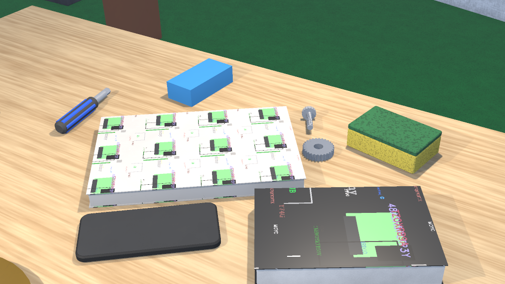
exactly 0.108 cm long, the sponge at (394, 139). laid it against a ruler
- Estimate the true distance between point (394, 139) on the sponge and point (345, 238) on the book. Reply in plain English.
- Straight line: 0.189 m.
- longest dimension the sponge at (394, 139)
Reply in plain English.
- It looks closer to 0.108 m, so I'd double-check that 0.108 cm.
